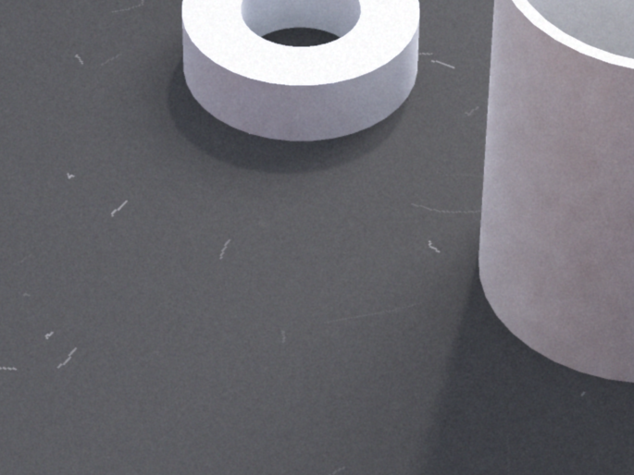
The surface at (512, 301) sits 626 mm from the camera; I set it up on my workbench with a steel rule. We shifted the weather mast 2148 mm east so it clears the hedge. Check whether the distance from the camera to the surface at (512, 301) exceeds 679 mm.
No
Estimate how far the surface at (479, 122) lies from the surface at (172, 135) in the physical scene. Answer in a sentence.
The surface at (172, 135) and the surface at (479, 122) are 69 mm apart.
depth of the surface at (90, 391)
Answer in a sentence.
Seen from the camera, the surface at (90, 391) lies at a depth of 618 mm.
